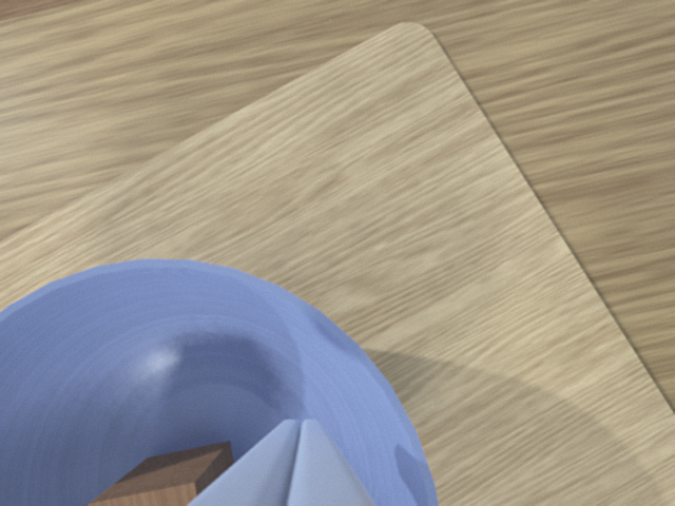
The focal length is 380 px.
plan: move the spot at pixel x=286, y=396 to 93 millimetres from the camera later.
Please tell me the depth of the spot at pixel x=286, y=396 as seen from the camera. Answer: roughly 186 millimetres
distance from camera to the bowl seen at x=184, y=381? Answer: roughly 190 millimetres
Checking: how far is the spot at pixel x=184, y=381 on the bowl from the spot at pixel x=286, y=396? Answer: roughly 52 millimetres
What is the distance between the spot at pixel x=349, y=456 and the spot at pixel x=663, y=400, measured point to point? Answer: roughly 153 millimetres
